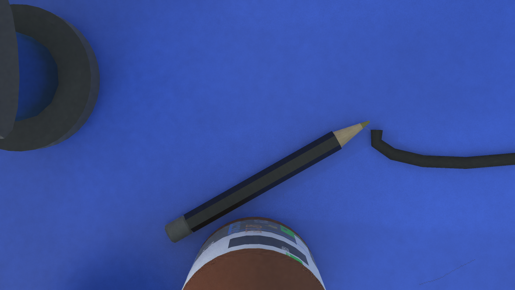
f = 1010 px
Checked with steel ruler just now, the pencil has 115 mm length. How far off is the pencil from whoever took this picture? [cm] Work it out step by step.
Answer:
Real size: about 11.5 cm, as given
Edge pixels: (167, 235), (369, 121)
Size in the image = sqrt((369 - 167)^2 + (235 - 121)^2) = 232 px
Distance = focal length * real size / size in the image = 1010 * 11.5 / 232 = 50.1 cm
